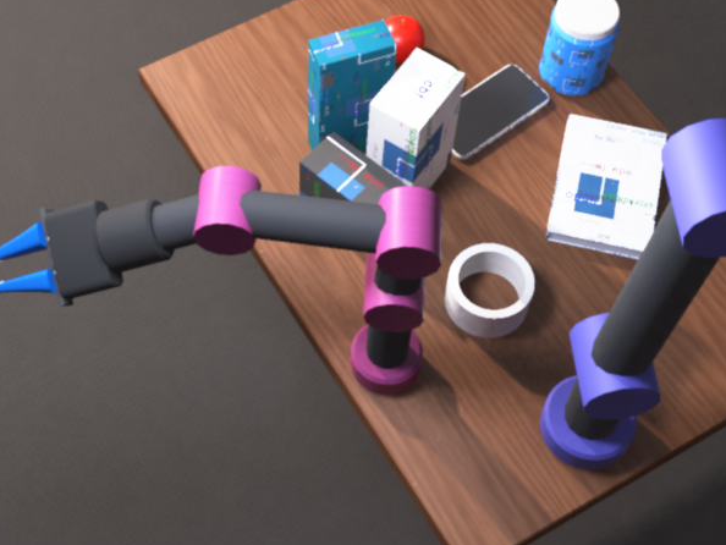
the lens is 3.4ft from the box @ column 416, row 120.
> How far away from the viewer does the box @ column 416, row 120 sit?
3.4ft.
